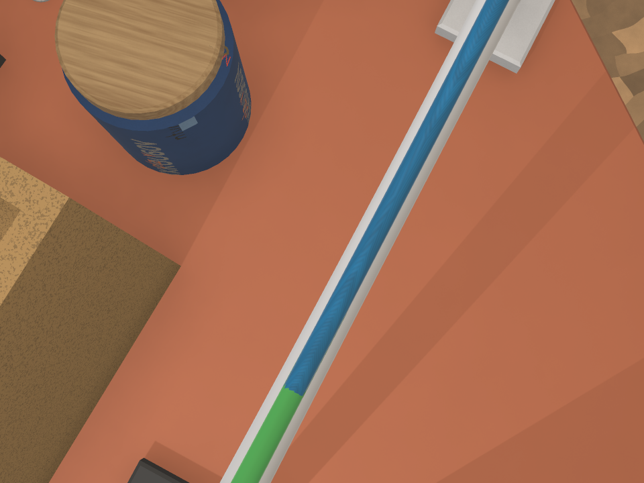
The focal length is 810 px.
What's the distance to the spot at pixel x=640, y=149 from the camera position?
around 506 millimeters
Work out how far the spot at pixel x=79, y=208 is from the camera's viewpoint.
around 293 millimeters
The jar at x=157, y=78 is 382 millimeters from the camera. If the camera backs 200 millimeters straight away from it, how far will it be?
582 millimeters
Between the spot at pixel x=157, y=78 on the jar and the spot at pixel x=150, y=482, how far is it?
around 230 millimeters
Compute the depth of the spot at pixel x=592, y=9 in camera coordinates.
around 1361 millimeters
